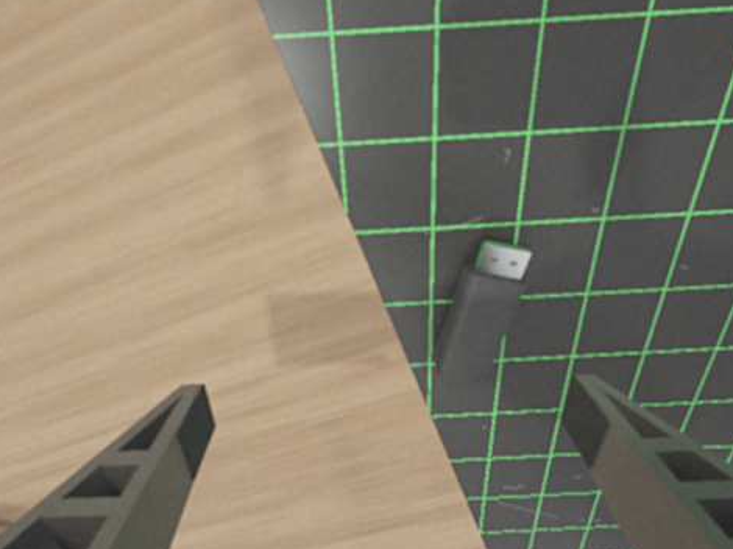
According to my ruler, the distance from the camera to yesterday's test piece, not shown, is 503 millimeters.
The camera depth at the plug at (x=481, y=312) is 121 millimeters.
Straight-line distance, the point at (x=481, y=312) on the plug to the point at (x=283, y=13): 96 millimeters.
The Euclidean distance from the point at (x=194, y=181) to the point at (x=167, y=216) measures 14 millimeters.
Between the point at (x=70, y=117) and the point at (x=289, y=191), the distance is 59 millimeters.
